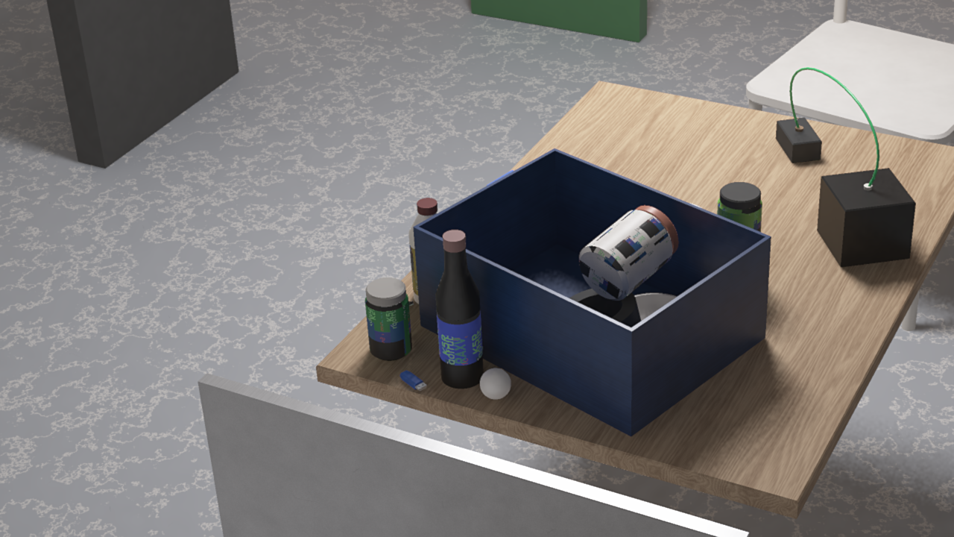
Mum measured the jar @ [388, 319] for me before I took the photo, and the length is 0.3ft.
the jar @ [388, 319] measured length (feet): 0.3
